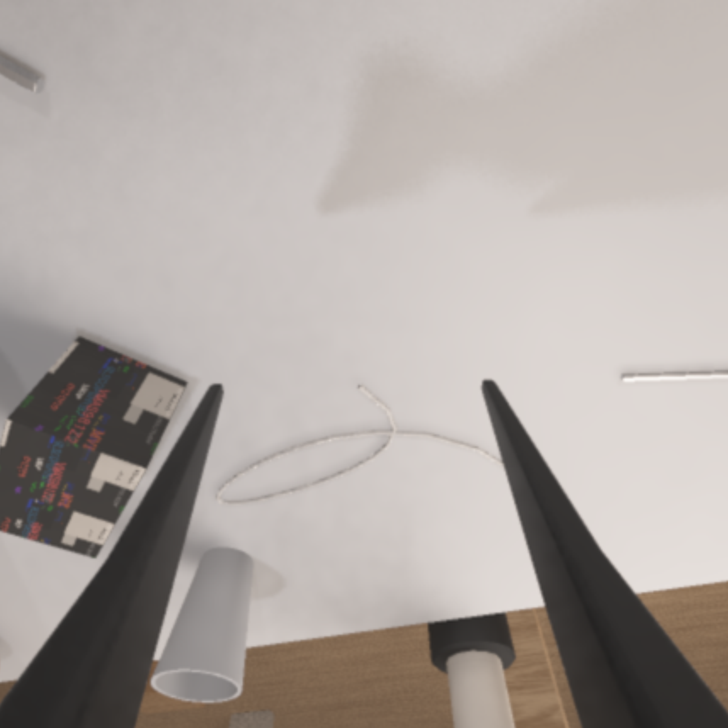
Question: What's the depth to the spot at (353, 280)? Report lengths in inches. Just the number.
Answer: 9.4

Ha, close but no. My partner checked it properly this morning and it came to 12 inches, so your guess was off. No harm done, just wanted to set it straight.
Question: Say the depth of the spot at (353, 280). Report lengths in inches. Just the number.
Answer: 12

